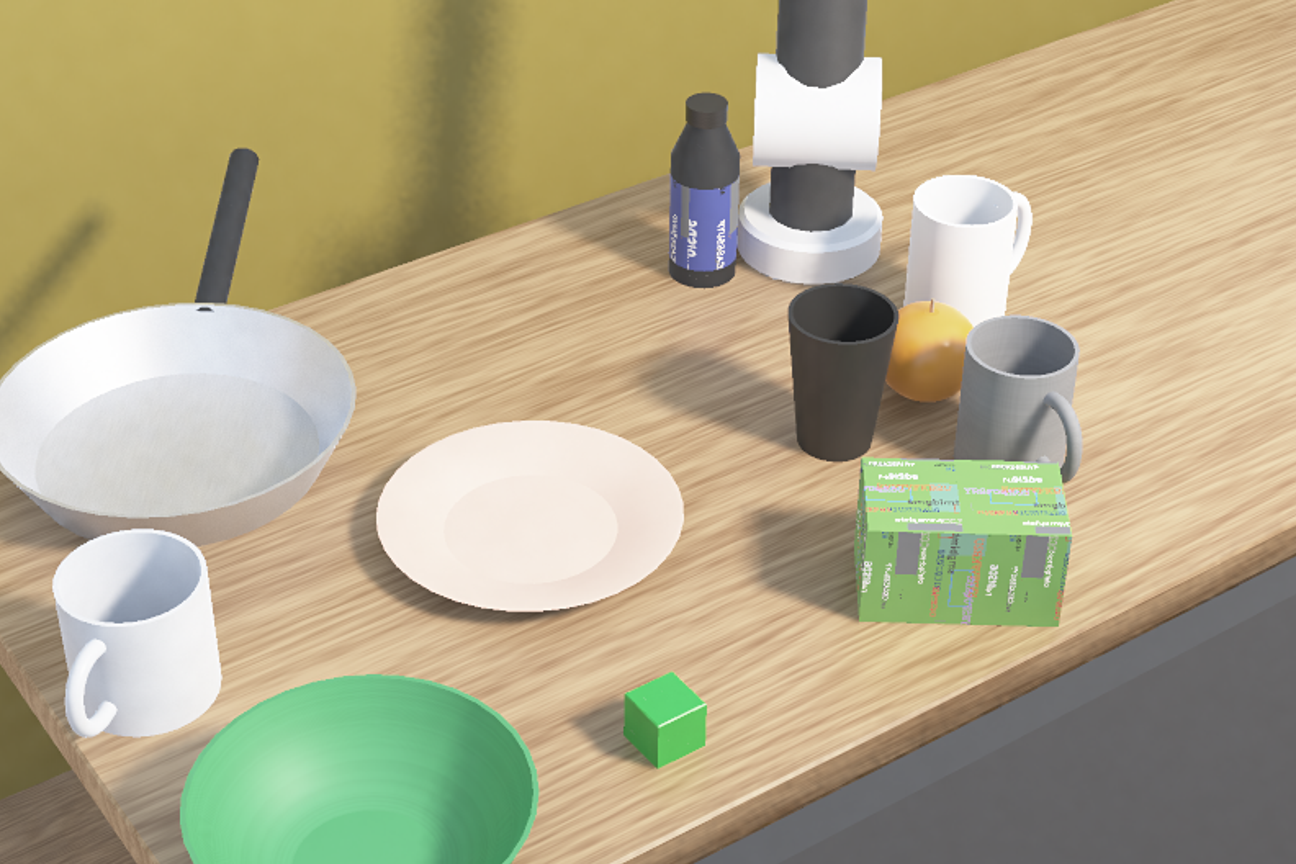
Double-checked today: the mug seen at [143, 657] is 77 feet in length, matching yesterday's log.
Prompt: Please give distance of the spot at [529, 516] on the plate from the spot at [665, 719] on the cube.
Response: They're about 0.8 feet apart.

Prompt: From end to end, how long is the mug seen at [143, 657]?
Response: That 77 feet doesn't fit this picture. I'd estimate 0.4 feet.

